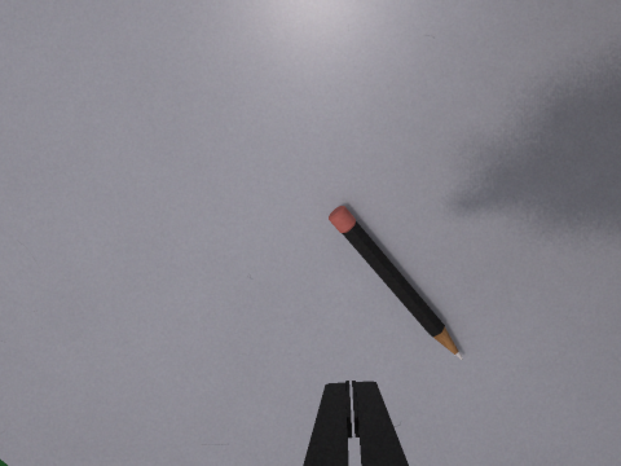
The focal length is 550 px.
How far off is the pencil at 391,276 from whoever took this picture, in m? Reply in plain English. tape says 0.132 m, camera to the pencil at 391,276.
It's 0.132 m away.
